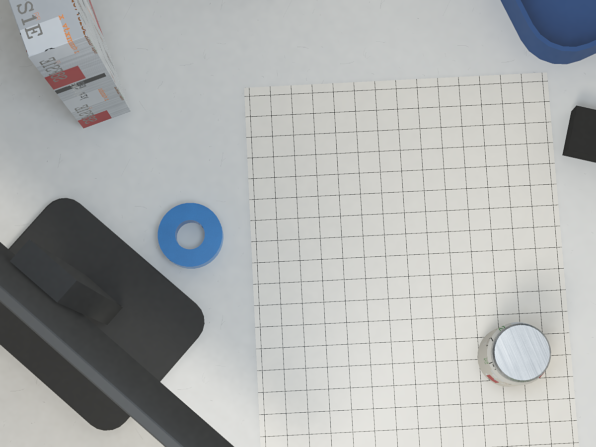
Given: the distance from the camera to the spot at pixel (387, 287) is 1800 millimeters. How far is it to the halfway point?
Going by the figure you gave, it's 900 millimeters.
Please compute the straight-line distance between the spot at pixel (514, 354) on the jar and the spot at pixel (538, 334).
The distance from the spot at pixel (514, 354) on the jar to the spot at pixel (538, 334) is 43 millimeters.
